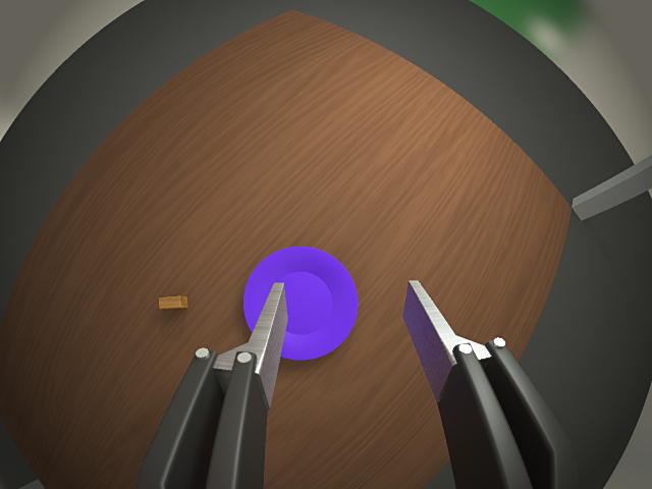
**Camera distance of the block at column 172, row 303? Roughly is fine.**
Around 0.38m

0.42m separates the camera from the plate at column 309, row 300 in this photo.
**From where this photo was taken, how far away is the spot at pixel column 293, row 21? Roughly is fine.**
Around 0.62m

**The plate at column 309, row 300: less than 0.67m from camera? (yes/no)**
Yes

